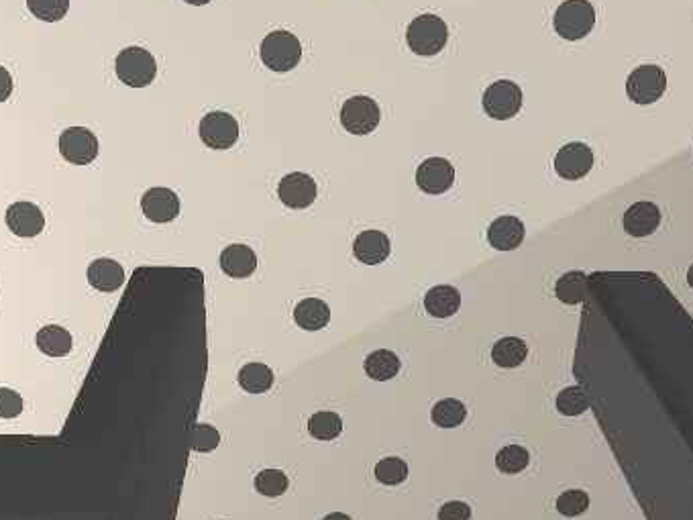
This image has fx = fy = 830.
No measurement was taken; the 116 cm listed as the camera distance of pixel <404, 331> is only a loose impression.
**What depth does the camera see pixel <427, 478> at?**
About 45 cm.

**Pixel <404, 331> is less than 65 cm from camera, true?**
Yes.

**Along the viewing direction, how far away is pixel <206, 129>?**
About 38 cm.

